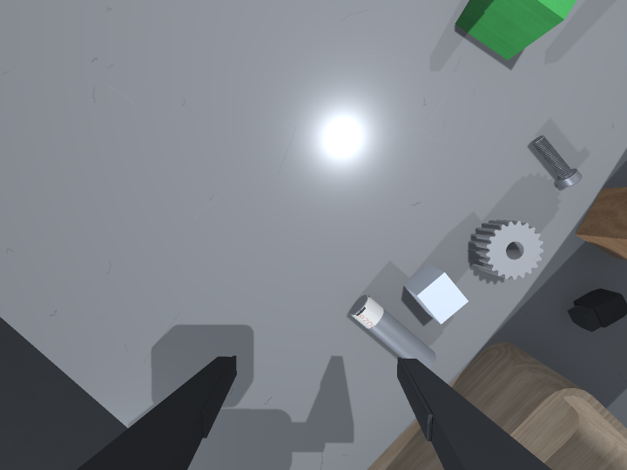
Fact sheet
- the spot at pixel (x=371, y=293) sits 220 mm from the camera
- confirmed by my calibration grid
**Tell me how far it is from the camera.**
220 mm.

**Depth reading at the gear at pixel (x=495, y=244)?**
Approximately 198 mm.

